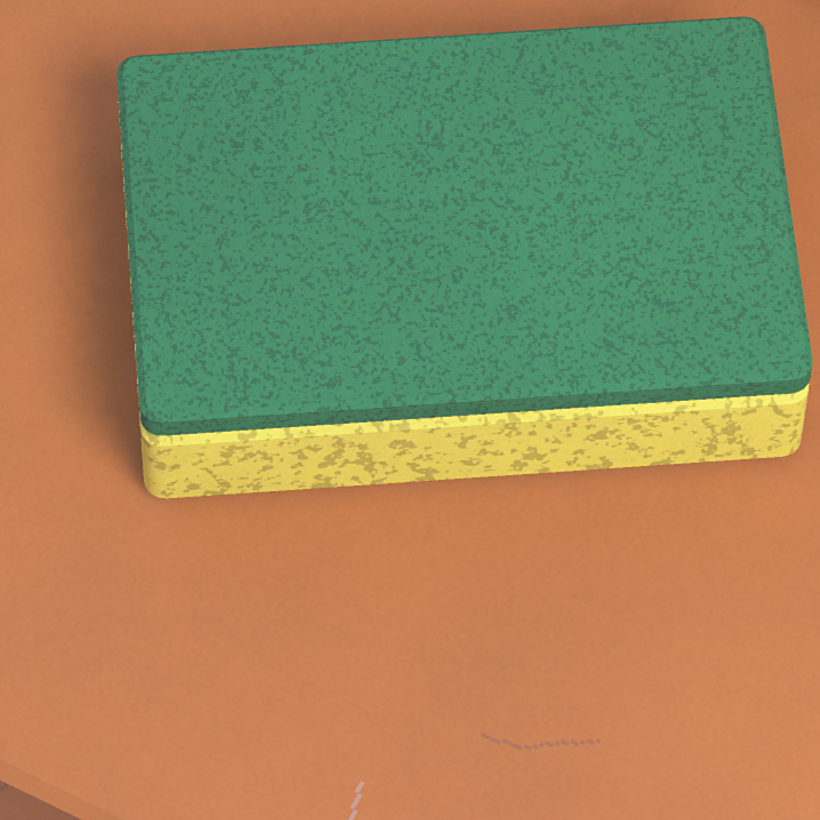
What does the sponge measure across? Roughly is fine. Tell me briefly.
roughly 3in

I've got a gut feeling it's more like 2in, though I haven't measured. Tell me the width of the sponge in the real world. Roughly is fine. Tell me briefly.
3in, roughly.

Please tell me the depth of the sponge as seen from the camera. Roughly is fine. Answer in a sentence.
The sponge sits about 31in away.

